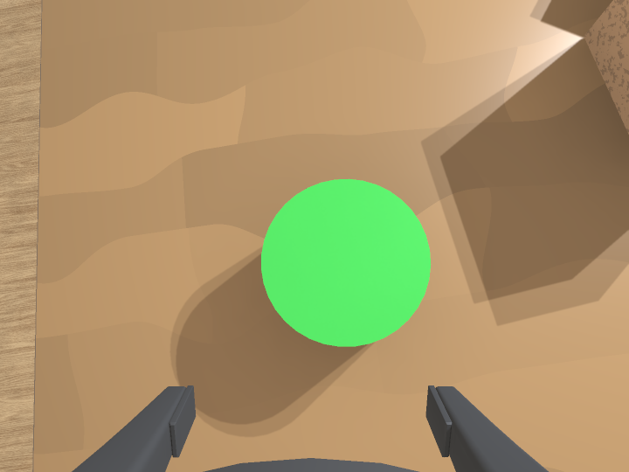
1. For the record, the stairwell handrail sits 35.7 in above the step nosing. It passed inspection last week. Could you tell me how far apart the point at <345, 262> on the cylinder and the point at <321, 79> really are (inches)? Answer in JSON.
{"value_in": 3.7}
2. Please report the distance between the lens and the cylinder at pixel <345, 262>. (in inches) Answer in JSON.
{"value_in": 5.2}
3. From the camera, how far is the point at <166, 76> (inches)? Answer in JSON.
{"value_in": 7.5}
